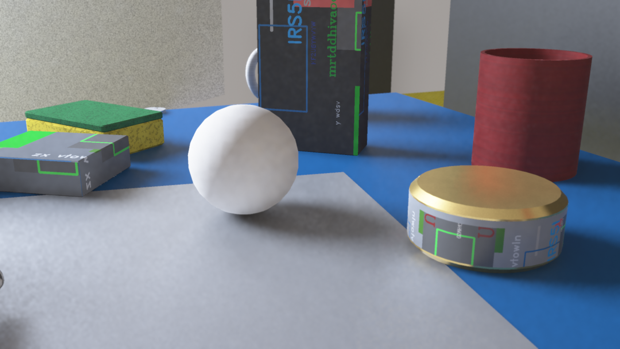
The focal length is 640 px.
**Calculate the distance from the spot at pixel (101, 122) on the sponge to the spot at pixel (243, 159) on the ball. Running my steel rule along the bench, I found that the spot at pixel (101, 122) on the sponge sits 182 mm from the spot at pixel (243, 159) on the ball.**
It's 182 mm.

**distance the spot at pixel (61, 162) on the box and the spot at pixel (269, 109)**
I get 162 mm.

